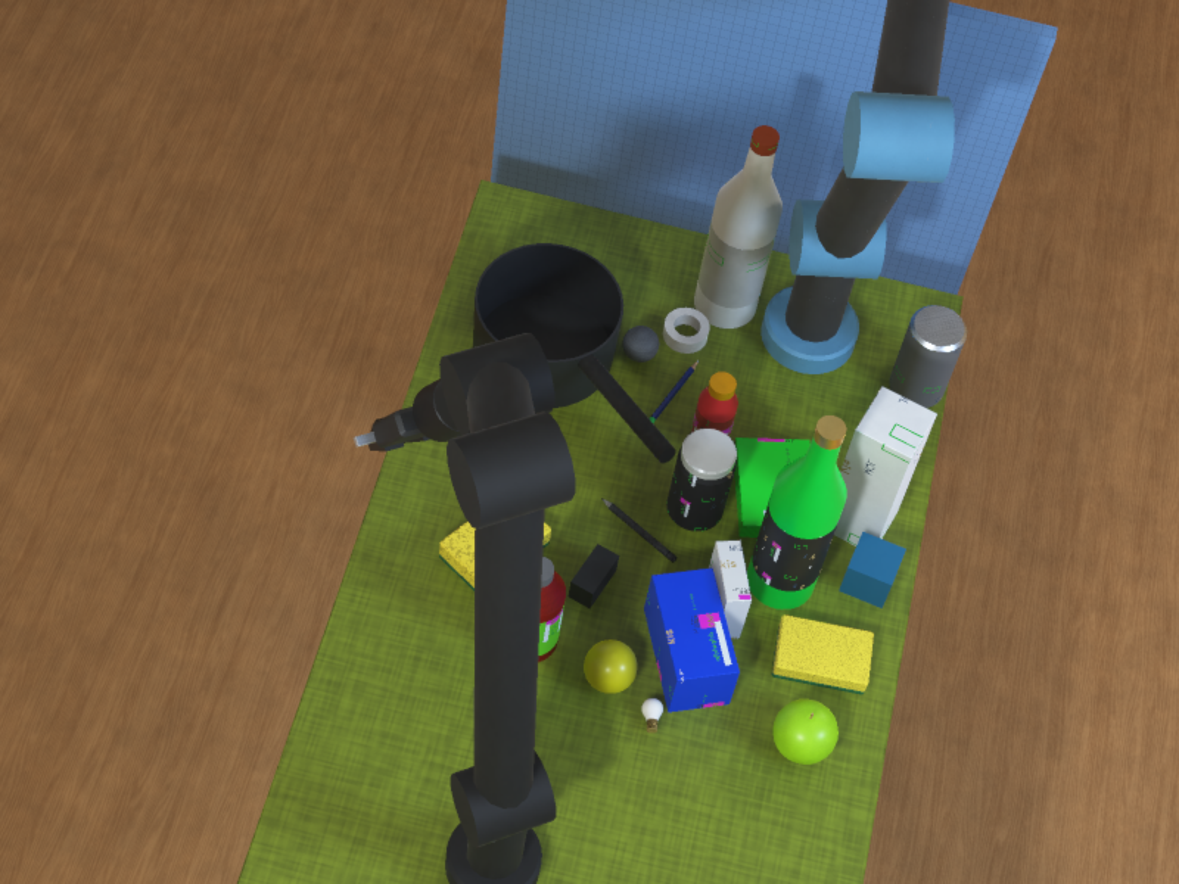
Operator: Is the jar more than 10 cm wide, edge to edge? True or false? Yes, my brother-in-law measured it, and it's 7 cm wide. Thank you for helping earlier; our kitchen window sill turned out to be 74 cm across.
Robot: False
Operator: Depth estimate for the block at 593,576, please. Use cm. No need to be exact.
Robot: About 273 cm
